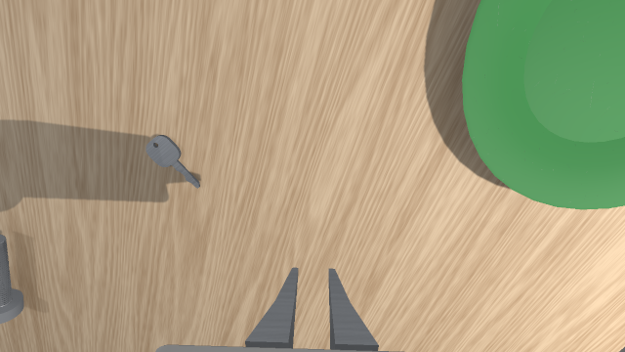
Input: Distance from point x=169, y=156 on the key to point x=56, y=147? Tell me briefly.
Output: roughly 9.3 cm
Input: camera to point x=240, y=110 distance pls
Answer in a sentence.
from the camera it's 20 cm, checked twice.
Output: No need to estimate: it's 20 cm.
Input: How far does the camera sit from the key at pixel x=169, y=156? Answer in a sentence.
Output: The depth is 21.4 cm.
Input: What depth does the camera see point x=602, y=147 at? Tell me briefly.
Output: 19.5 cm.
